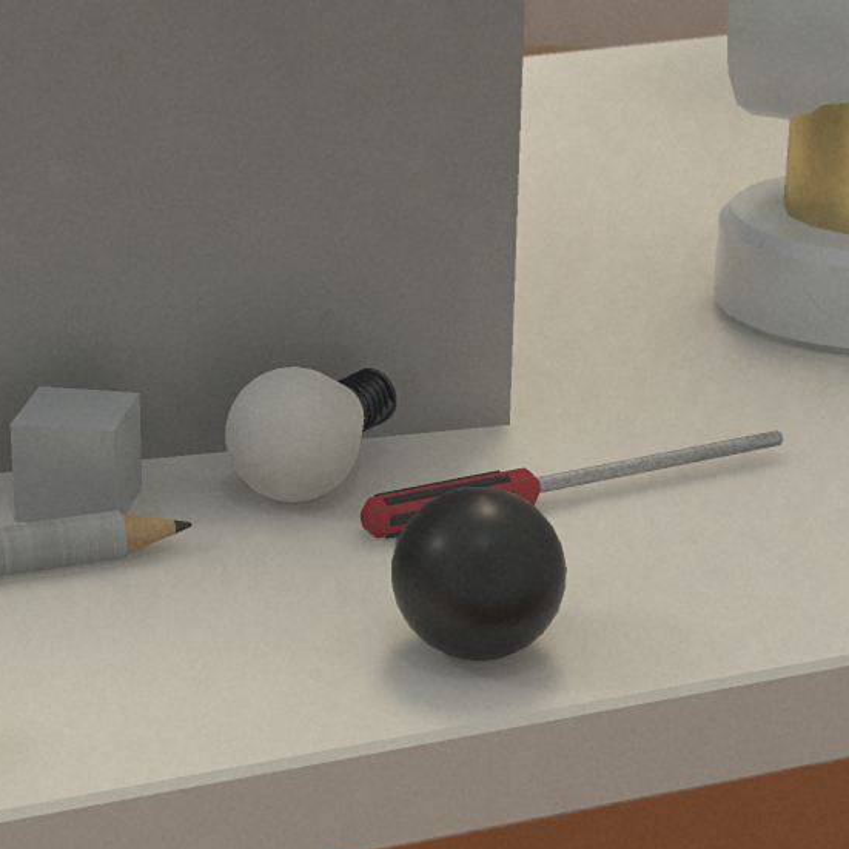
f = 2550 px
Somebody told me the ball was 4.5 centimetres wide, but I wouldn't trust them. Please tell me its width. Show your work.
Distance: about 61.8 cm
Opposite edges: (392, 573), (566, 573)
Apparent span = 566 - 392 = 174 px
Physical span = distance * apparent span / focal length = 61.8 * 174 / 2550 = 4.2 cm
